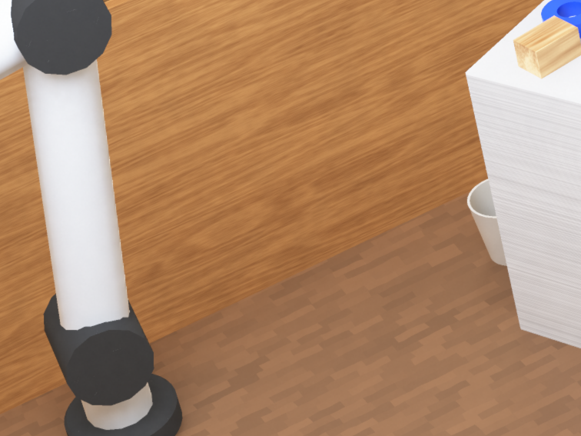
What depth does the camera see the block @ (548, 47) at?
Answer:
Its depth is about 3.15 m.
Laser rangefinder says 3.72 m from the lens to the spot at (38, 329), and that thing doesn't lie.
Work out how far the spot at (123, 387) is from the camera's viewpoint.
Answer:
3.25 m.
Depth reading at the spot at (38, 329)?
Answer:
No need to estimate: it's 3.72 m.
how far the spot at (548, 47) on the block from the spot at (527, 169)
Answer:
0.15 m
